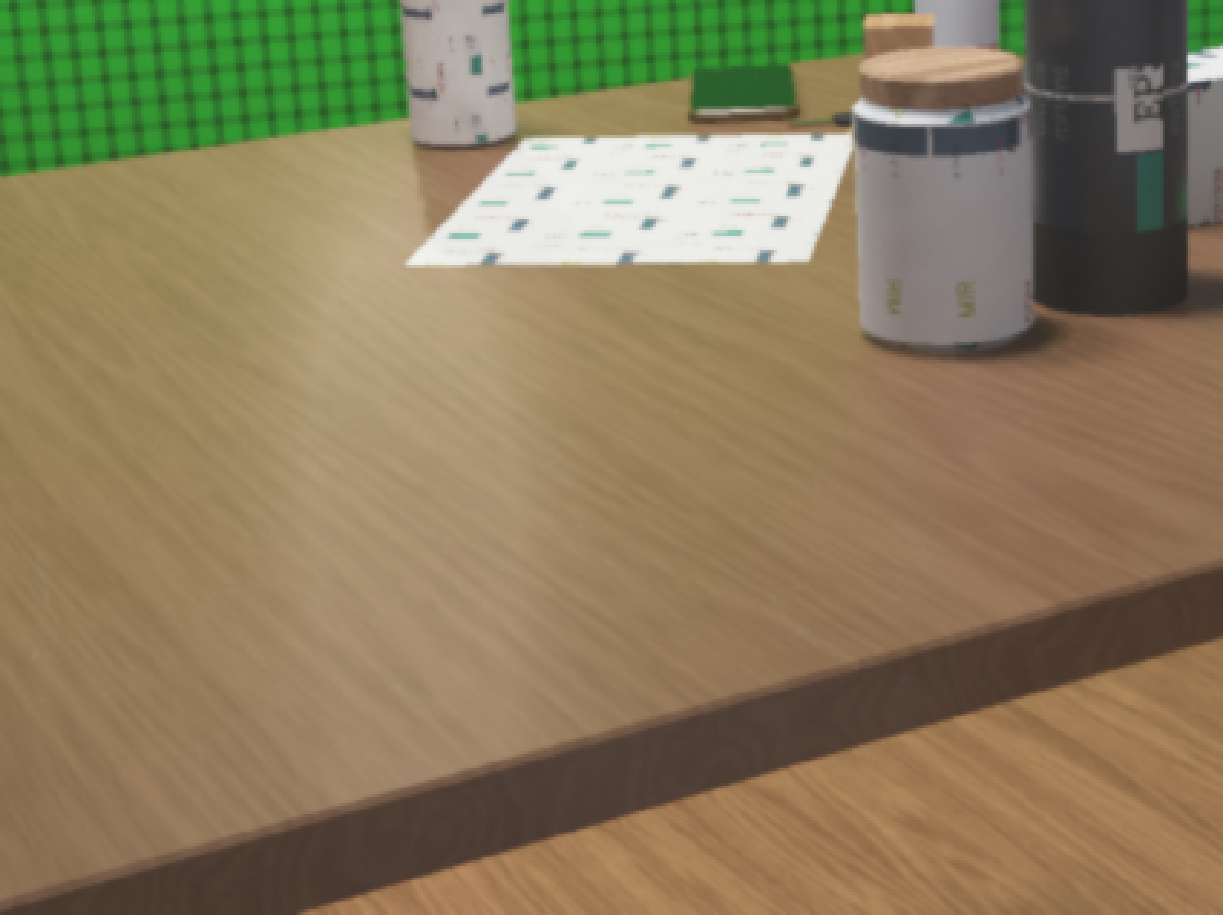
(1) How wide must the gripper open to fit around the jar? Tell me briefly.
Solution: Width-wise, the jar comes in at 77 millimetres.
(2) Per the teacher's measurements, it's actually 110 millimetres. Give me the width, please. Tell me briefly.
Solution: Measured across, the jar comes to 110 millimetres.
